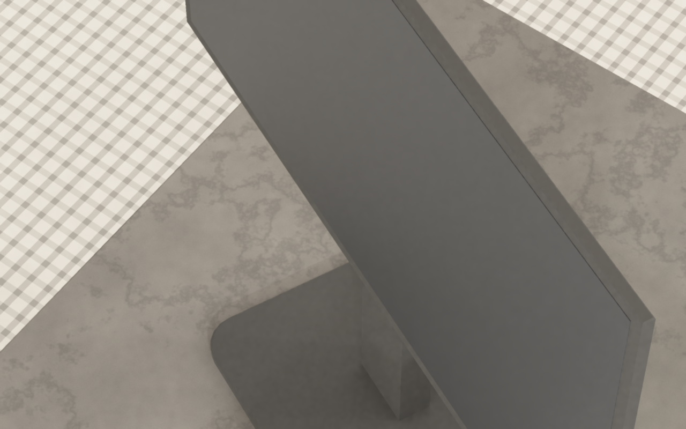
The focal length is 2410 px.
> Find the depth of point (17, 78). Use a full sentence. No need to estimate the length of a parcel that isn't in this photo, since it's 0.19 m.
The scene depth at point (17, 78) is 2.7 m.
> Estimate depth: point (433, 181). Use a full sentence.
The distance between the lens and point (433, 181) is 1.4 m.
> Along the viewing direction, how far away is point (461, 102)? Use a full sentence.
The depth of point (461, 102) is 1.3 m.
